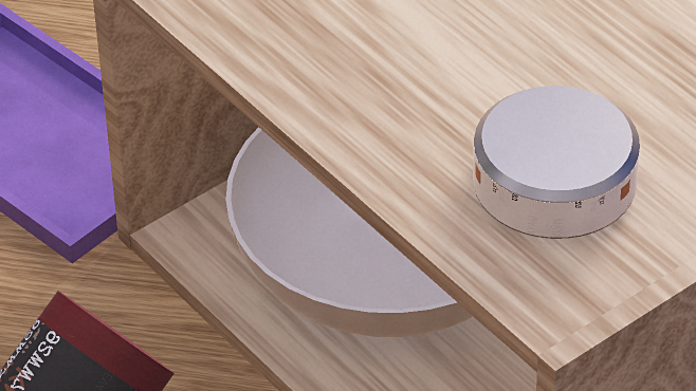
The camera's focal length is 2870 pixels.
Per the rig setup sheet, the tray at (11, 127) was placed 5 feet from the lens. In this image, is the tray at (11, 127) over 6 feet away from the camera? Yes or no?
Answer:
No.
